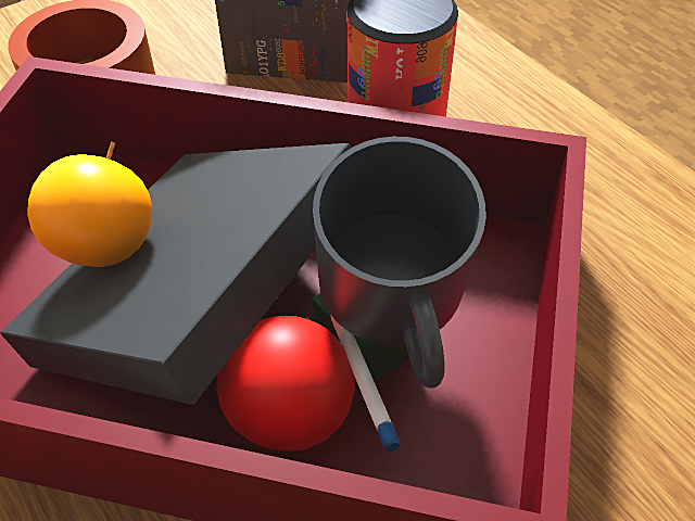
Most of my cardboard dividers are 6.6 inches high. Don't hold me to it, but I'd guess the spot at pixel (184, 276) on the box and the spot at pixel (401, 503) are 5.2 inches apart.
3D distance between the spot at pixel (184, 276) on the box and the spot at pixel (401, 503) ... 6.4 inches
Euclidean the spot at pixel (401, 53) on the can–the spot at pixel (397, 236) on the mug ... 5.3 inches
